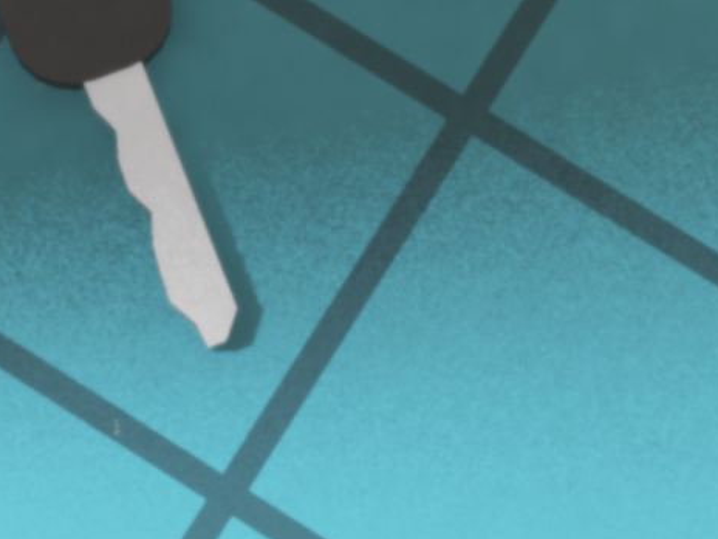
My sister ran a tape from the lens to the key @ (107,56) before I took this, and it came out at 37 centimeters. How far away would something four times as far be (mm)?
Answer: It works out to 1480 mm.
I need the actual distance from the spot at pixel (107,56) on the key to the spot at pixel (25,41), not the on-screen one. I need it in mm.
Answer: I get 10 mm.
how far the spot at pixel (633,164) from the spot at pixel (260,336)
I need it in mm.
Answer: 47 mm
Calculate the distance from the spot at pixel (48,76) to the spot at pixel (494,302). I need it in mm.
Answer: Straight line: 57 mm.
